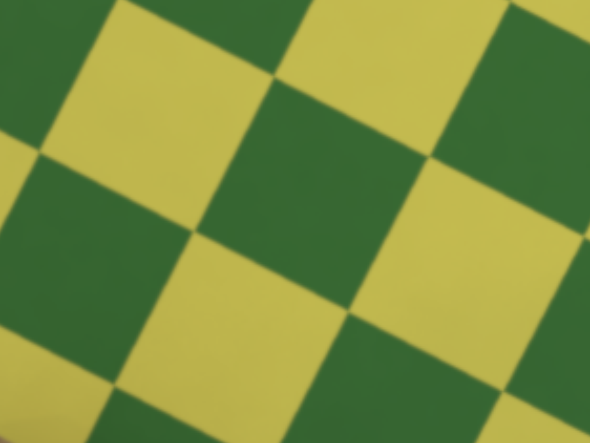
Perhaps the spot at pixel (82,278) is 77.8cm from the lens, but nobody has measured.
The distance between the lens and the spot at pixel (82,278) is 16cm.
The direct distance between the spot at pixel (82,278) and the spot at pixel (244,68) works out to 5cm.
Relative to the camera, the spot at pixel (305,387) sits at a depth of 16.4cm.
